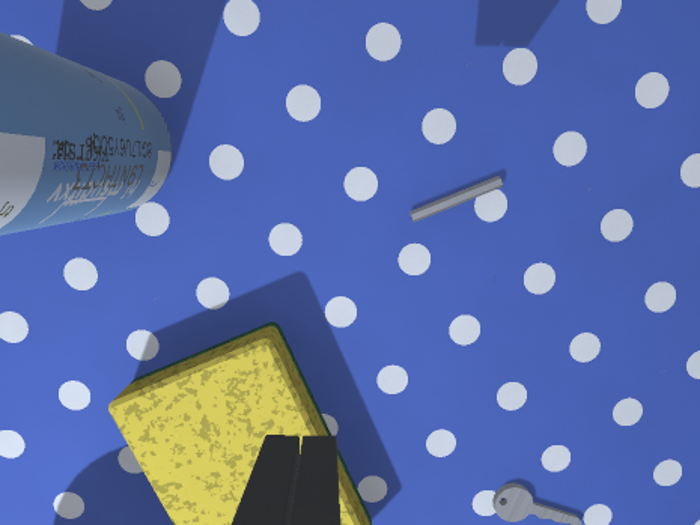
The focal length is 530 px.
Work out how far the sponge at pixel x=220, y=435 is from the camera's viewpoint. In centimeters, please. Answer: 21.6 cm
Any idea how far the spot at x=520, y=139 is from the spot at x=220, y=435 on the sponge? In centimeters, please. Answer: 17.5 cm
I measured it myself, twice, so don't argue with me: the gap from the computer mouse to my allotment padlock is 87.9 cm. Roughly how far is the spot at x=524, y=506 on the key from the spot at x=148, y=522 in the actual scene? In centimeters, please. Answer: 18.2 cm
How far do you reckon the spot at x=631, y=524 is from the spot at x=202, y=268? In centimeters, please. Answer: 24.3 cm
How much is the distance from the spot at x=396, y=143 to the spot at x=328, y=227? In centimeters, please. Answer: 4.5 cm
